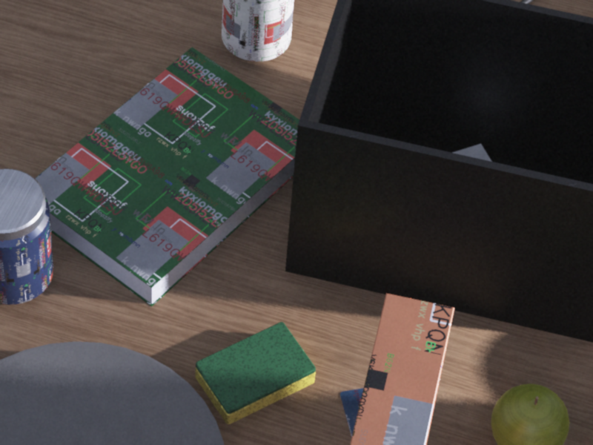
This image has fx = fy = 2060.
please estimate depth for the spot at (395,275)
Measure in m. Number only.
1.94
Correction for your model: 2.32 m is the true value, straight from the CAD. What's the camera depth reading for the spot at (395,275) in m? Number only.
2.32
